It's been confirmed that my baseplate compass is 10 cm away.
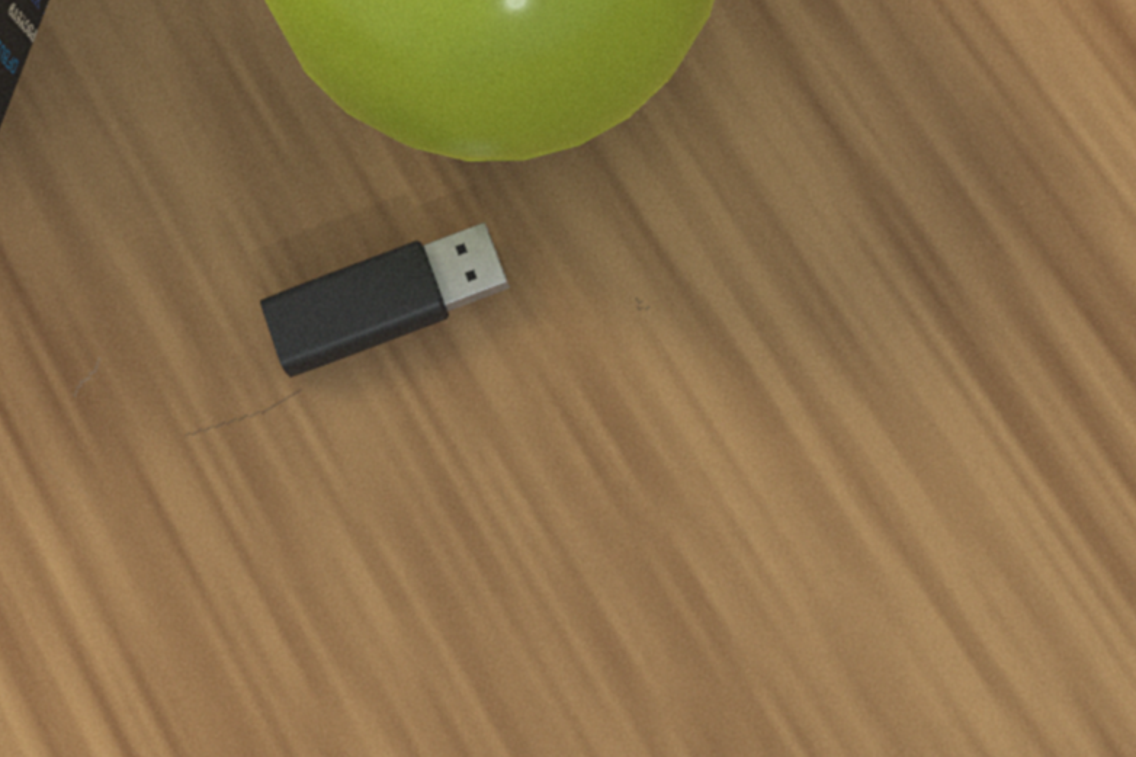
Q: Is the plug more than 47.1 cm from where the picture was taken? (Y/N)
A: N
